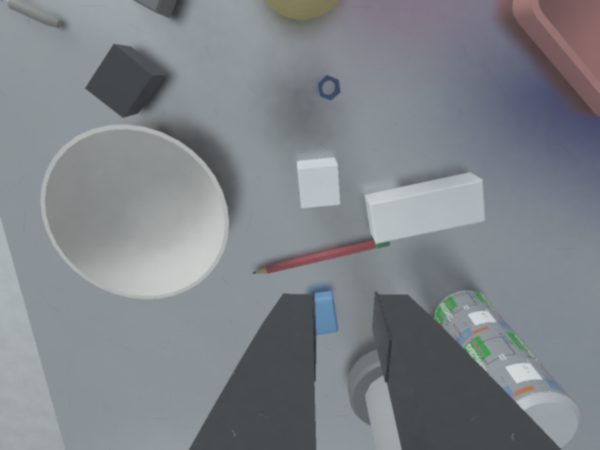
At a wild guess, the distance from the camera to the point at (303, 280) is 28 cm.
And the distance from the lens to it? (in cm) 37.1 cm
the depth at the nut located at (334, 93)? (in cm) 30.5 cm
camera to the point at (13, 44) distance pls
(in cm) 29.7 cm
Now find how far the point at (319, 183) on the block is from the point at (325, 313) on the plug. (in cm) 12.6 cm
